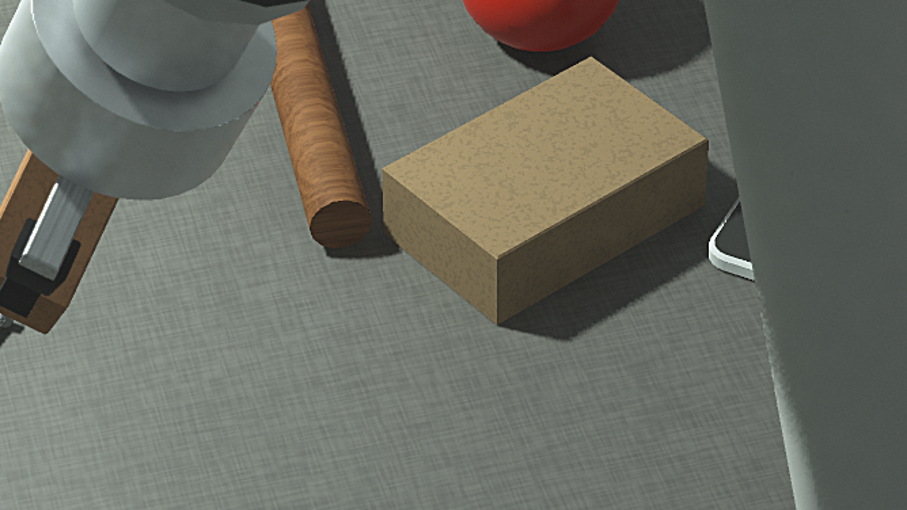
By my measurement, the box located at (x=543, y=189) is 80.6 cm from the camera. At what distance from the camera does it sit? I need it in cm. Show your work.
Distance from the camera = 80.6 cm (your figure)
There's nothing to calculate: the depth is 80.6 cm.
